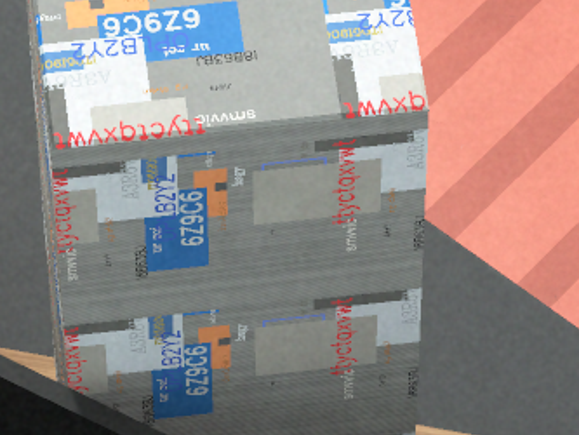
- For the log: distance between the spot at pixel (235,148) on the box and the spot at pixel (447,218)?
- 115 centimetres
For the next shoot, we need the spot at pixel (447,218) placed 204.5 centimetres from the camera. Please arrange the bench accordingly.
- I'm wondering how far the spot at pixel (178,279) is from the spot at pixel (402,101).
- 6.4 centimetres
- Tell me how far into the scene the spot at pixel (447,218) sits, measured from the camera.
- 200.3 centimetres
